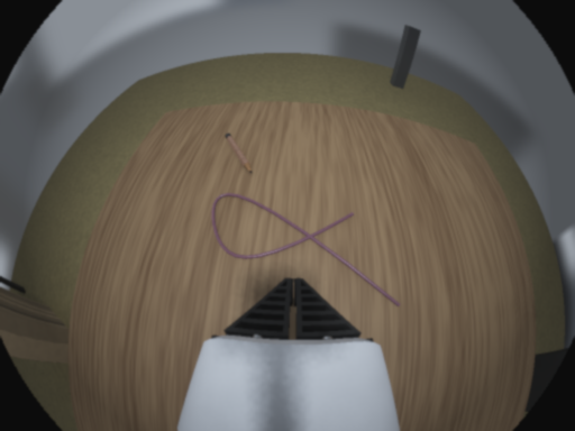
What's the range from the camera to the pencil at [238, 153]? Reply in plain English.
About 262mm from the camera.
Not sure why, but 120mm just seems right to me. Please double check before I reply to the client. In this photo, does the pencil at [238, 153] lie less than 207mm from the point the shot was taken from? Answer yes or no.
No
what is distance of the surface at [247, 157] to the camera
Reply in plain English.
Looks like 270mm.
